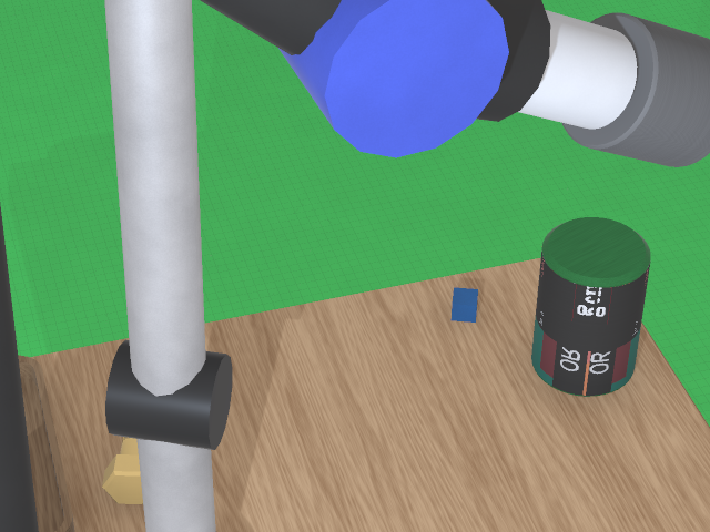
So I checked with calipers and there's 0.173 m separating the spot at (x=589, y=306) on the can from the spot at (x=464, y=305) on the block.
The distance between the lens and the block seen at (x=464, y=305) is 1.718 m.
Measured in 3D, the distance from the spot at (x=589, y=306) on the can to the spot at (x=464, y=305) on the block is 0.173 m.
